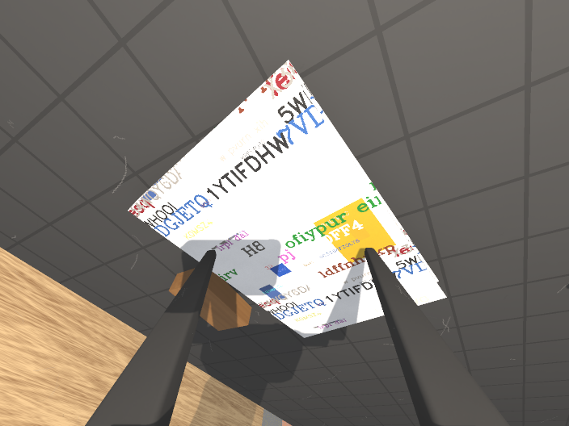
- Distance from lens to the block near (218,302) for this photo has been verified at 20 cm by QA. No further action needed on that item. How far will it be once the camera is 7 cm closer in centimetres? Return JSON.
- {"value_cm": 13}
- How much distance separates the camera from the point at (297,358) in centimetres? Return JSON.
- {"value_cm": 29}
